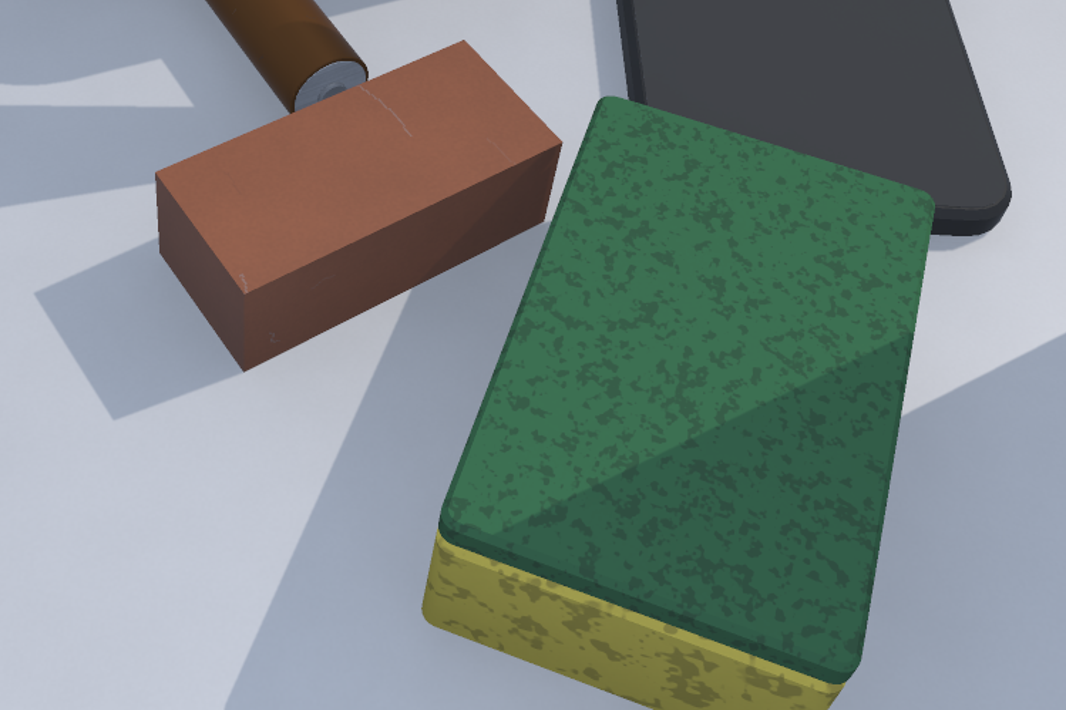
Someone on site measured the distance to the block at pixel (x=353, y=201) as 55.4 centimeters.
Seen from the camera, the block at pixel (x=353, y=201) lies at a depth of 55.4 centimeters.
